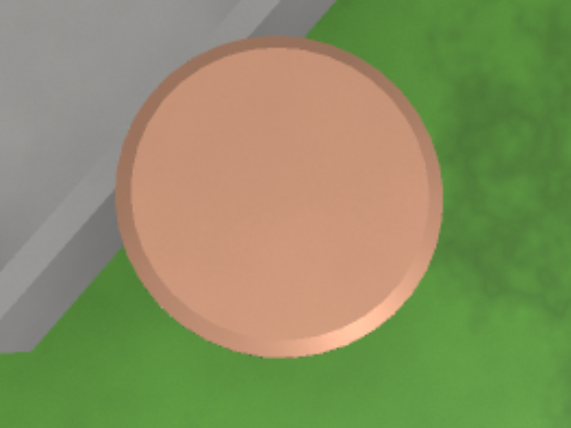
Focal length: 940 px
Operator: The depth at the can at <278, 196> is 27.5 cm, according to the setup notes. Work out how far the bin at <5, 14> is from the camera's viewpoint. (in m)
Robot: 0.422
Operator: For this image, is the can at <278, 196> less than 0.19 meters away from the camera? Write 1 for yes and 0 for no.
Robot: 0
